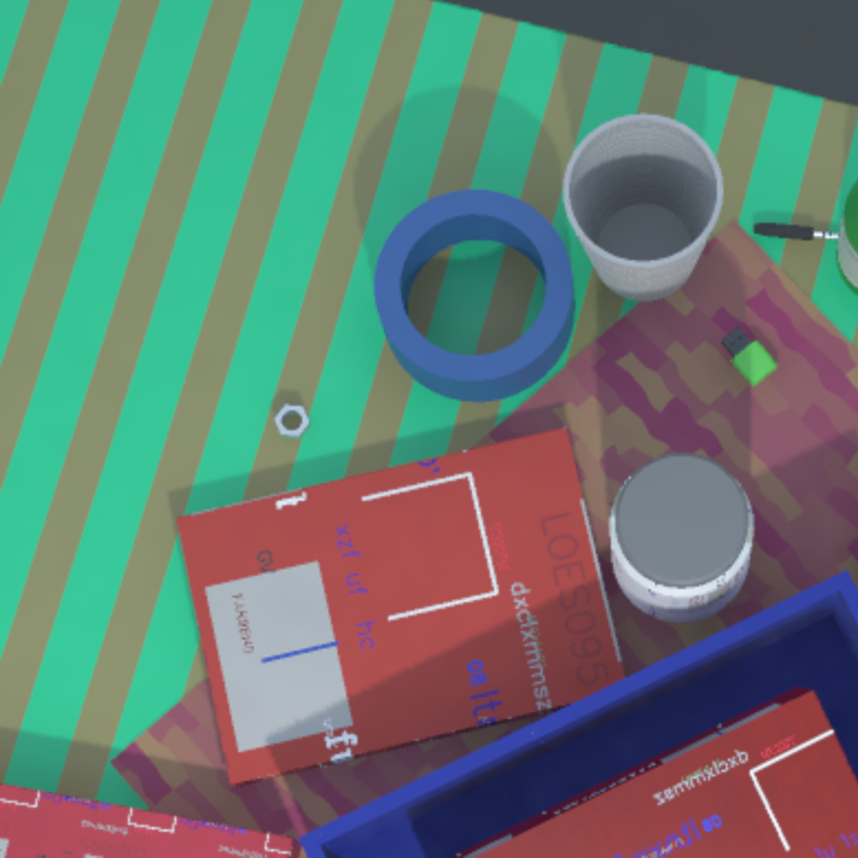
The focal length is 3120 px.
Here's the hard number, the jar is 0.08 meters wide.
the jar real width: 0.08 meters
